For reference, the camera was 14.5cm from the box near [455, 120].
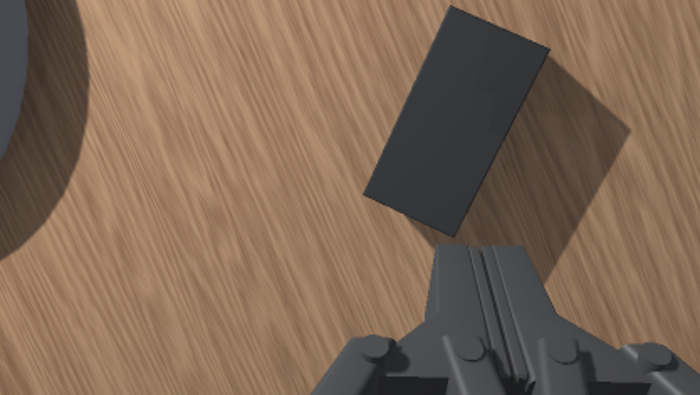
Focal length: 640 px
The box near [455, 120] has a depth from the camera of 14.5cm.
